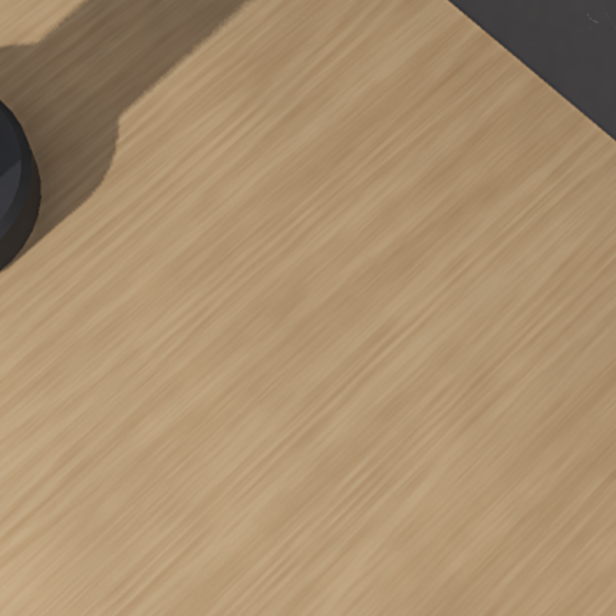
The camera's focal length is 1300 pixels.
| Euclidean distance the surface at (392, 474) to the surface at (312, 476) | 3.4 cm |
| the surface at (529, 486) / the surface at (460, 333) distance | 7.2 cm |
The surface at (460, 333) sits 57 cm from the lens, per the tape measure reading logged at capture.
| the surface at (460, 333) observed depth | 57 cm |
